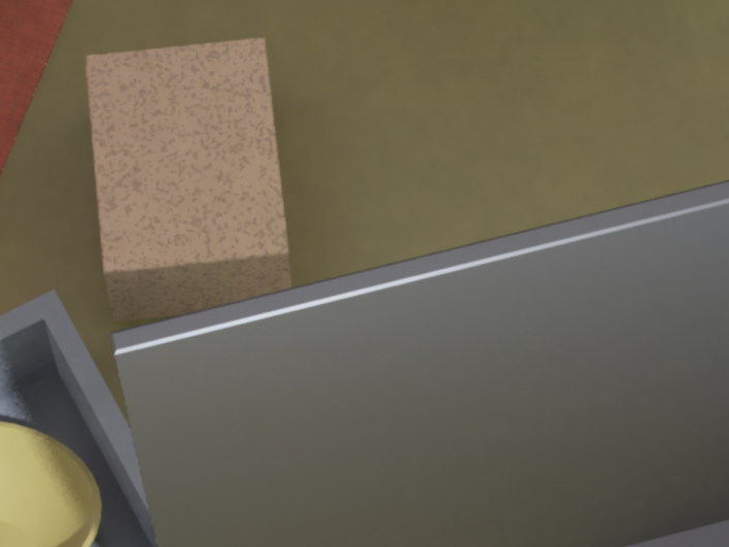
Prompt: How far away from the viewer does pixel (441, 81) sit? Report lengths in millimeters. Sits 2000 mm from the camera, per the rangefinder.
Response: The depth is 2000 mm.

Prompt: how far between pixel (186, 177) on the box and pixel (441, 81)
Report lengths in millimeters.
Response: I get 210 mm.

